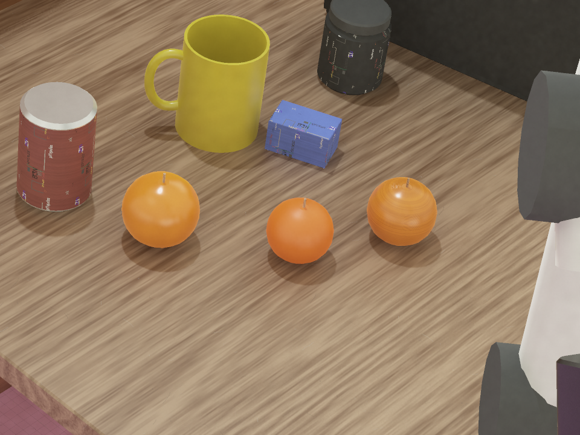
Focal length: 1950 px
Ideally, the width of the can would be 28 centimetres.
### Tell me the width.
7 centimetres

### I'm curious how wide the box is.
8 centimetres

